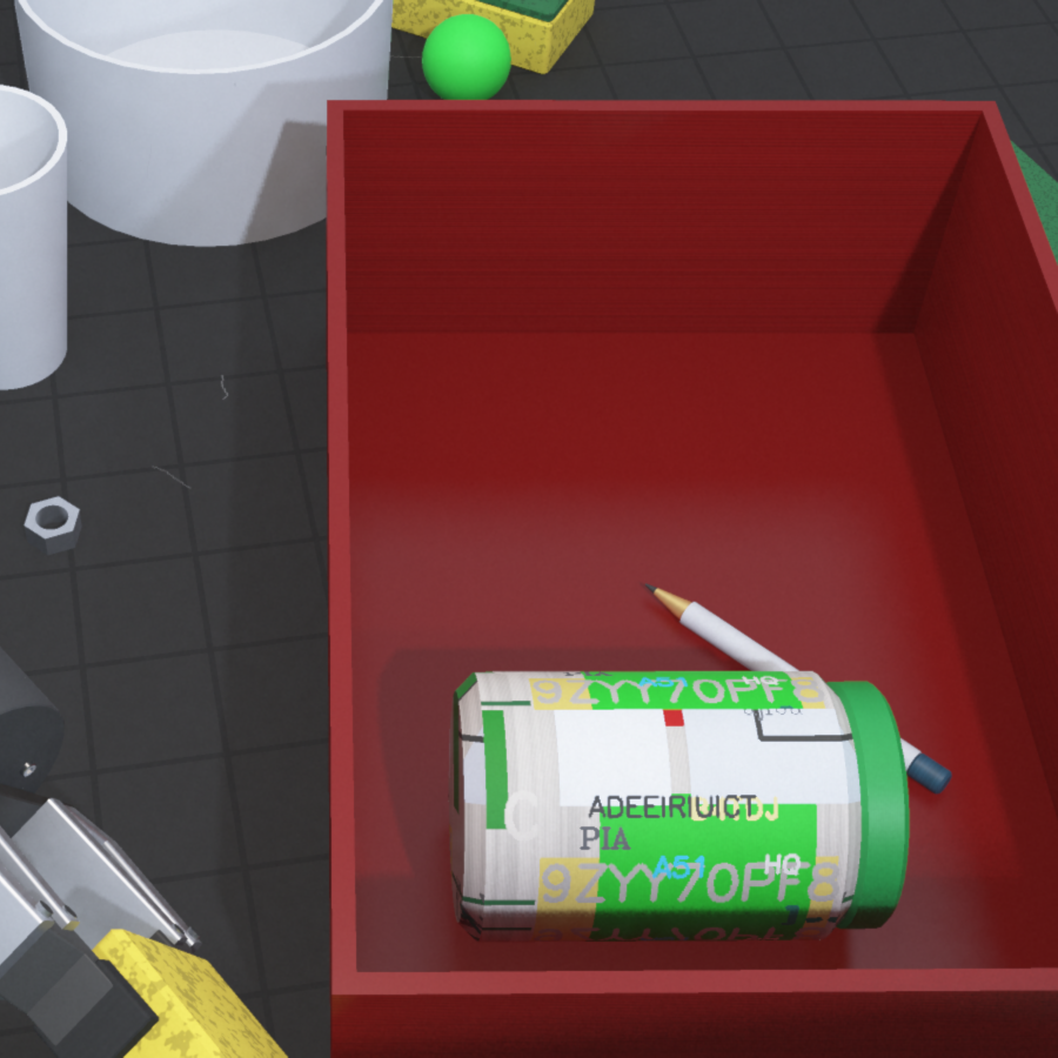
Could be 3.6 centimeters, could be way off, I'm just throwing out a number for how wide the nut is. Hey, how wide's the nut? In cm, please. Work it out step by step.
Distance ≈ 75.1 cm
Opposite edges: (26, 533), (80, 518)
Size in pixels = √((80 − 26)² + (533 − 518)²) = 56 px
Focal length ≈ 1940 px
Real size = distance × size in pixels ÷ focal length = 75.1 × 56 ÷ 1940 = 2.2 cm
